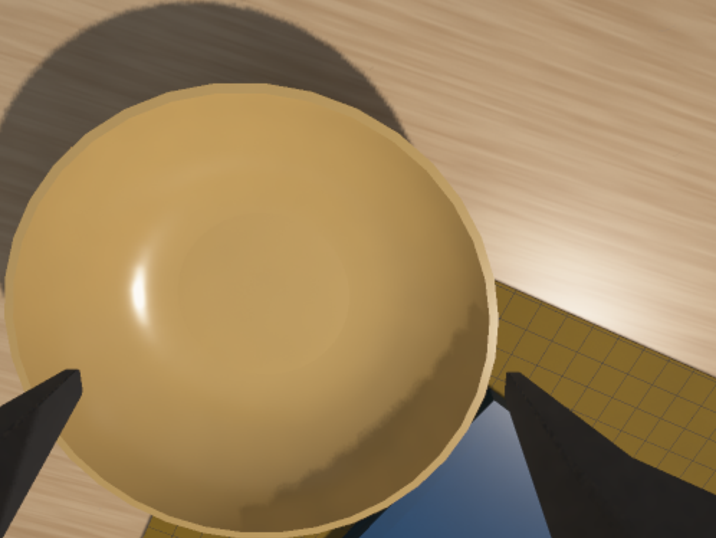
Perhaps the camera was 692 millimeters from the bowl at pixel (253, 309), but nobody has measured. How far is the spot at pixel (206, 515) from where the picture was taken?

271 millimeters

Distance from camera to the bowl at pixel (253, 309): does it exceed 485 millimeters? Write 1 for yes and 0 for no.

0

